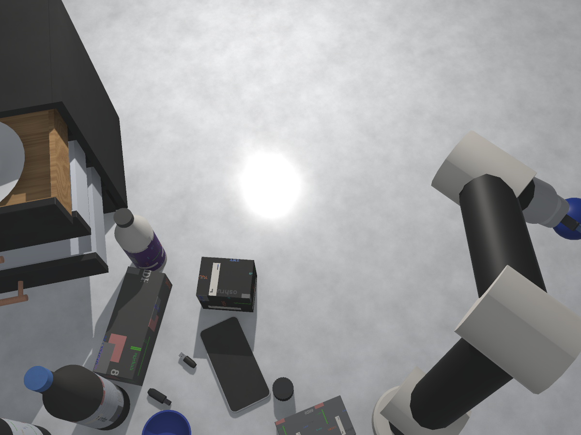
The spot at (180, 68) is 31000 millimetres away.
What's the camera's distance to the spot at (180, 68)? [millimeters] I think there's been a mix-up: it looks like 1299 millimetres, not 31000 millimetres.
